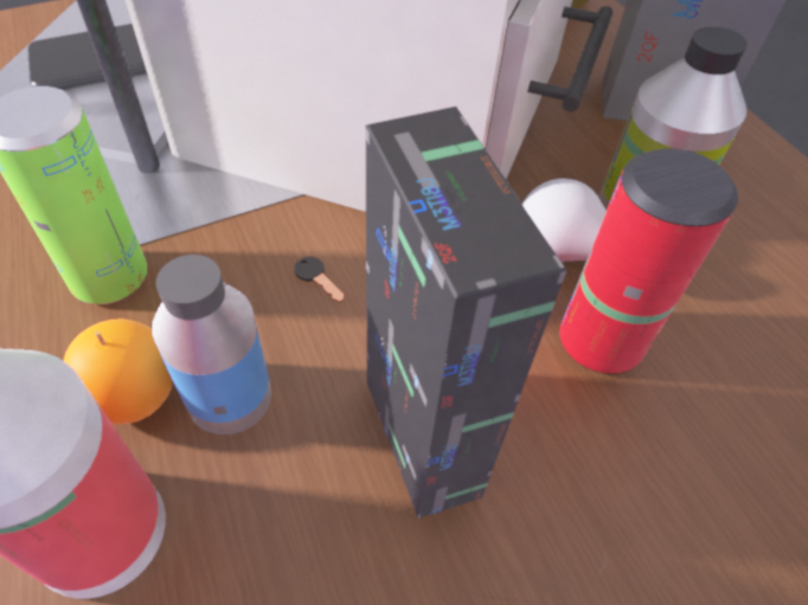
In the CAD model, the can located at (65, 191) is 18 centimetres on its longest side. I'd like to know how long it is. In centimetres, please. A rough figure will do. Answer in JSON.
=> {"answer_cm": 18}
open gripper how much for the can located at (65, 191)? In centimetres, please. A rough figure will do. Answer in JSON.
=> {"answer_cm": 7}
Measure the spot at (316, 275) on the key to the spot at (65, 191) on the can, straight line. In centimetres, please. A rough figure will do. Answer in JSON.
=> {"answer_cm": 22}
